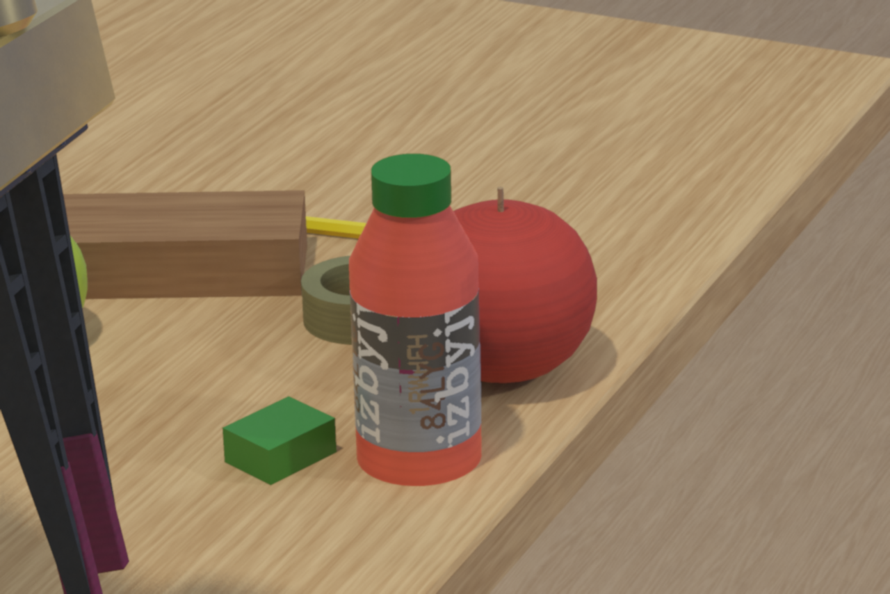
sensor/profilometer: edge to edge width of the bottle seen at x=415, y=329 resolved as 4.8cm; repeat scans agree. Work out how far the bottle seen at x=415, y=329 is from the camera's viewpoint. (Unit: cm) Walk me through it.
Actual size = 4.8 cm (as stated)
Endpoints: (351, 321), (479, 318)
Size in pixels = sqrt((479 - 351)**2 + (321 - 318)**2) = 128 px
Focal length ~ 2920 px
Depth = focal length * actual size / size in pixels = 2920 * 4.8 / 128 = 109.5 cm
